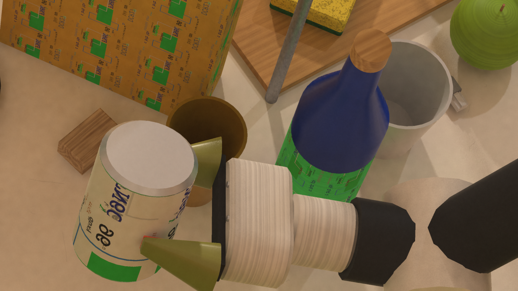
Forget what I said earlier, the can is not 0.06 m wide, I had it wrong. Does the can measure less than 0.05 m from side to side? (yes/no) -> No
